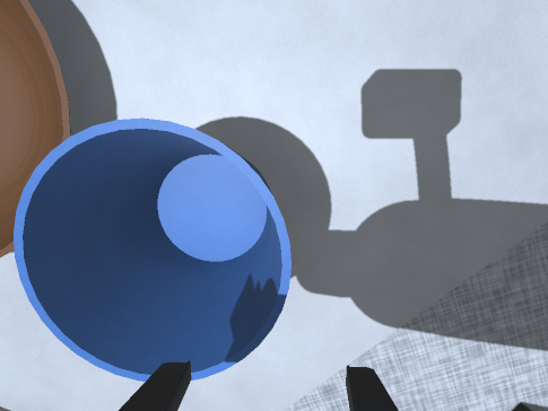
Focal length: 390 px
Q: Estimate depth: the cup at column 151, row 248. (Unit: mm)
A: The camera is 196 mm from the cup at column 151, row 248.
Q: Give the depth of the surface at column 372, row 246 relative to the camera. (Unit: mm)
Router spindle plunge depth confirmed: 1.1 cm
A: I'd say 207 mm.
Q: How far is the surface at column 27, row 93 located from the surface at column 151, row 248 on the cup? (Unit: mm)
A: It comes to 98 mm.
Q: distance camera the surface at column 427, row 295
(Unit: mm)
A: The camera is 209 mm from the surface at column 427, row 295.
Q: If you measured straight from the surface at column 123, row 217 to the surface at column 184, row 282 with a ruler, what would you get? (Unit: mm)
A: Close to 41 mm.
